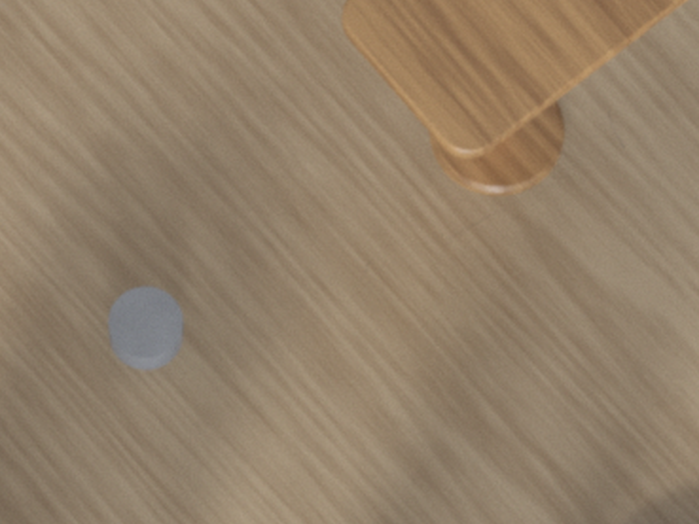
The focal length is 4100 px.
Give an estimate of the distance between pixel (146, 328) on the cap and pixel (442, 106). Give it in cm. ~19 centimetres
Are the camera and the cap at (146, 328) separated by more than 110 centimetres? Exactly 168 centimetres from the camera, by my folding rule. yes
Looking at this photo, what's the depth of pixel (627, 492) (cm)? ~168 centimetres
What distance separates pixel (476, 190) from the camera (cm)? ~172 centimetres
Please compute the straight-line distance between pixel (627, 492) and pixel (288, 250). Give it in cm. ~17 centimetres
